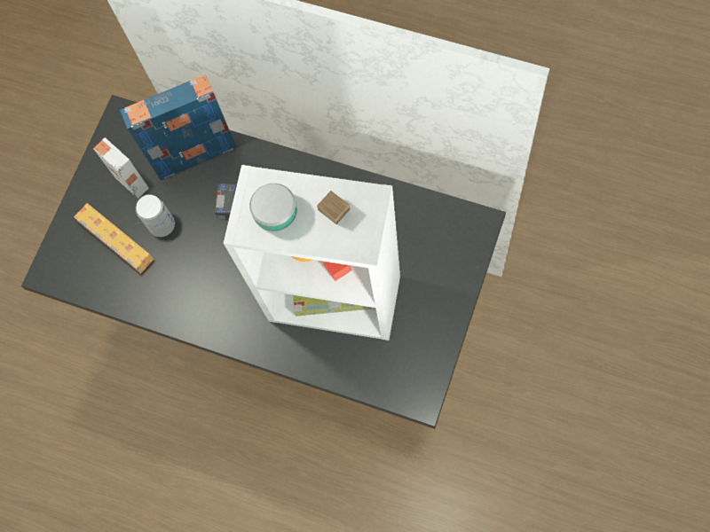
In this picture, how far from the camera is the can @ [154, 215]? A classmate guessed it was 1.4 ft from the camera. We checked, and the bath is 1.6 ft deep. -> 7.5 ft
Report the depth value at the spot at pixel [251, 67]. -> 8.1 ft
